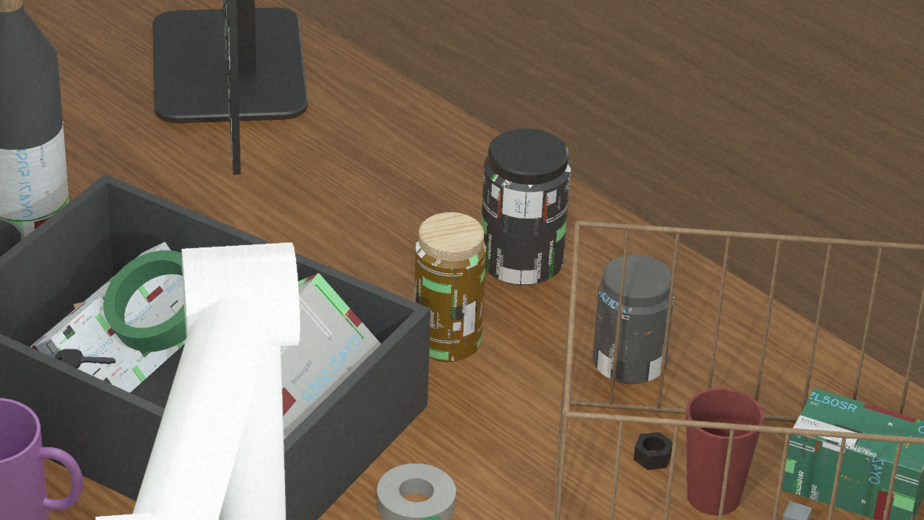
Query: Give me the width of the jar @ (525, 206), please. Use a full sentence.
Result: The width of the jar @ (525, 206) is 0.08 meters.
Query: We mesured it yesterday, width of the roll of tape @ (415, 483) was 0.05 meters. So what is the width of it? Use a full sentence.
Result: The width across the roll of tape @ (415, 483) works out to 0.05 meters.
